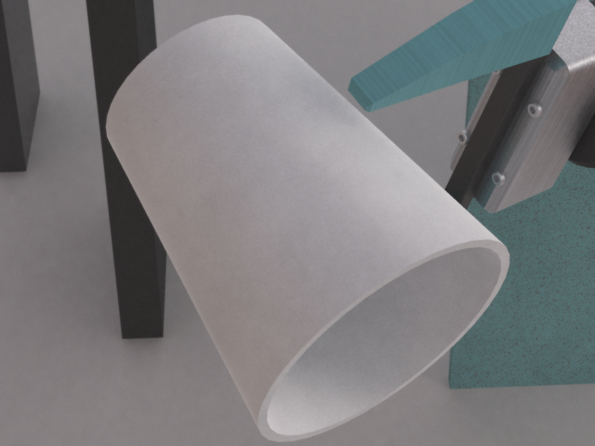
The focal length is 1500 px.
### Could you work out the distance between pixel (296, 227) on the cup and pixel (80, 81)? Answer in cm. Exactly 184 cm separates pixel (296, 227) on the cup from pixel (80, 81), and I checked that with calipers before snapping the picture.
184

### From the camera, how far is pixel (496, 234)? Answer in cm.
149

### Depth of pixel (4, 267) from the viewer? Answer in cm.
178

